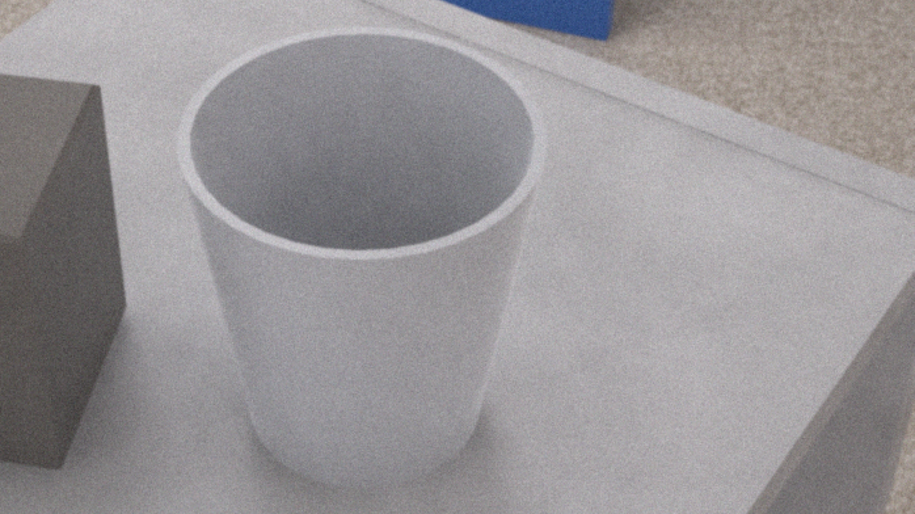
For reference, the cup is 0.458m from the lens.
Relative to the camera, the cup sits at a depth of 0.458m.
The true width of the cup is 0.068m.
